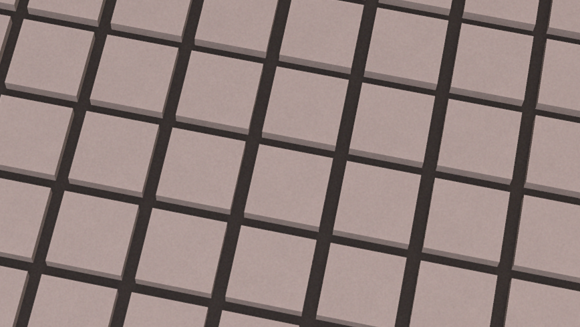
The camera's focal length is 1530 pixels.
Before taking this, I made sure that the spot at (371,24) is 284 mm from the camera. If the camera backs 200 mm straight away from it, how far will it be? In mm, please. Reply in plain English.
That comes to 484 mm.
